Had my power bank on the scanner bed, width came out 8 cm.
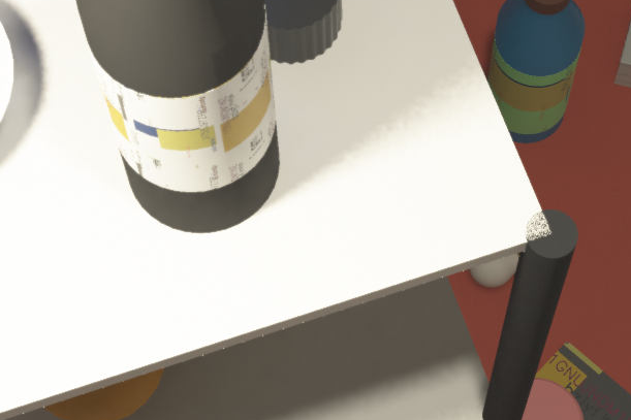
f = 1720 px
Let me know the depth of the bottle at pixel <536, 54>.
111.5 cm
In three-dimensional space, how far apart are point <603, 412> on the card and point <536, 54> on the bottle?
24.4 cm
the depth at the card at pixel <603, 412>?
115 cm
